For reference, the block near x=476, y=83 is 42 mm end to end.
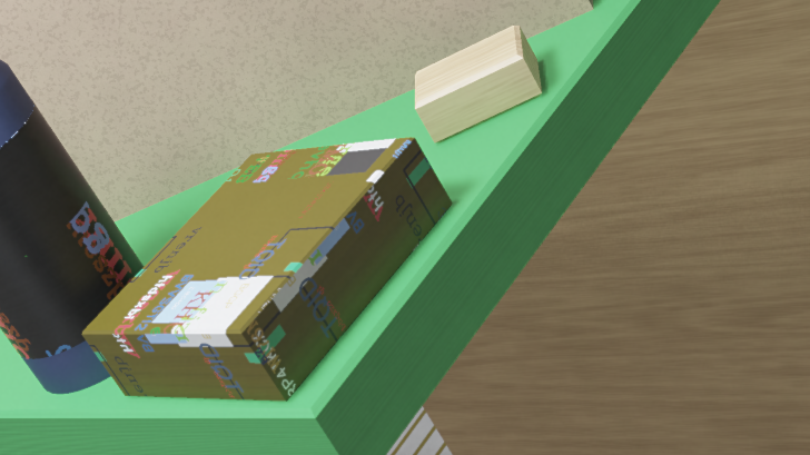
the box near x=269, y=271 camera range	552 mm
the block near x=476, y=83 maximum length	42 mm
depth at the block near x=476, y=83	620 mm
